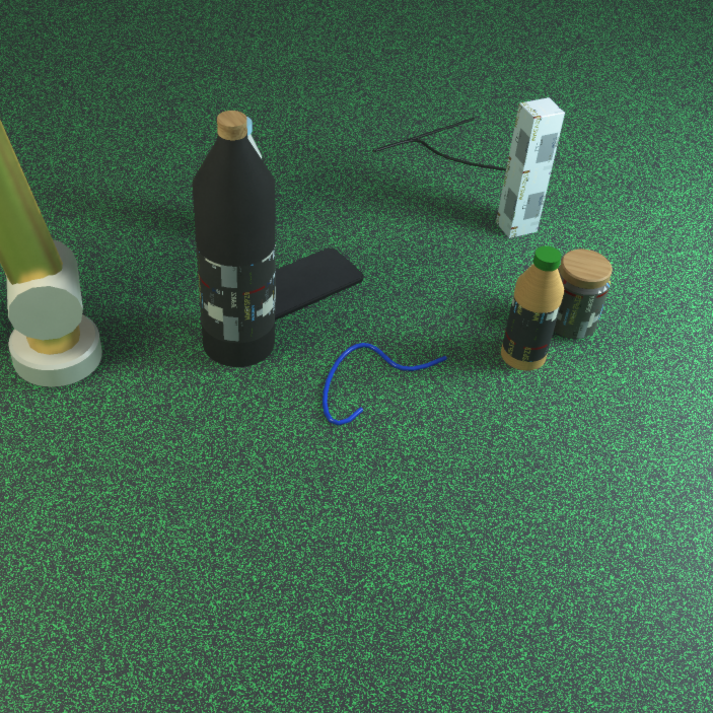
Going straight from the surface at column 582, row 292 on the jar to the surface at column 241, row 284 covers 16.4 in.
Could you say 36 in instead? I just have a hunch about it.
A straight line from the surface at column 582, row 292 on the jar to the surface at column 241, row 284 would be 16.4 in long.
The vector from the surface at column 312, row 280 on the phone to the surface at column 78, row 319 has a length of 12.9 in.
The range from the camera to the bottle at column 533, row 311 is 47.1 in.
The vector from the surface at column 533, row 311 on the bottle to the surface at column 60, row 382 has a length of 21.8 in.
